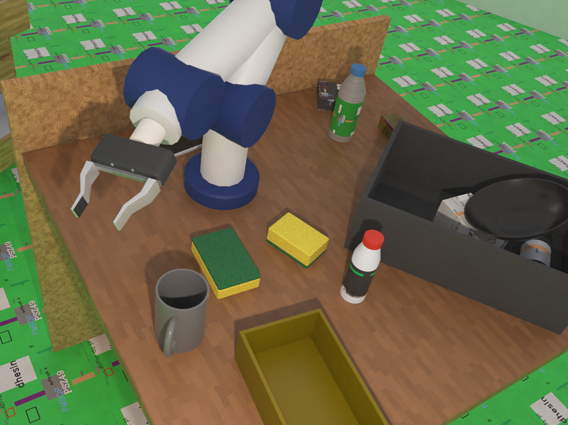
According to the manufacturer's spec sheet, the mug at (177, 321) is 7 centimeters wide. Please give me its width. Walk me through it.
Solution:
Real size ≈ 7.0 cm (from the question)
Answer: 7.0 cm
